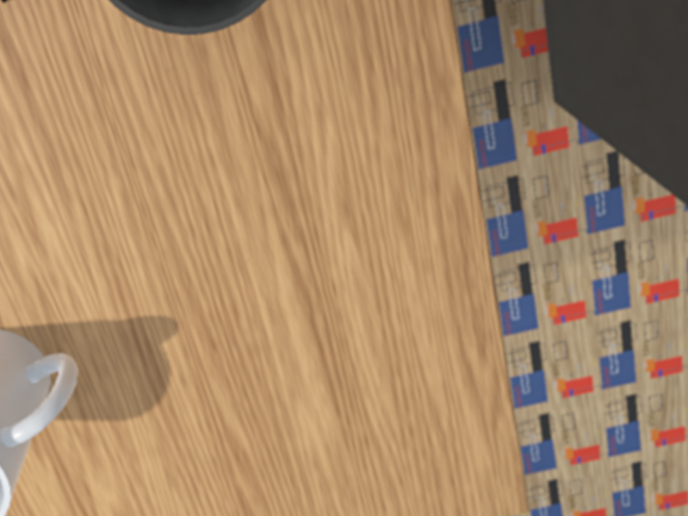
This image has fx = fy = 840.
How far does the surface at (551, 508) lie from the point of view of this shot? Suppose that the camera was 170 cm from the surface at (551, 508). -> From what you told me, 170 cm.
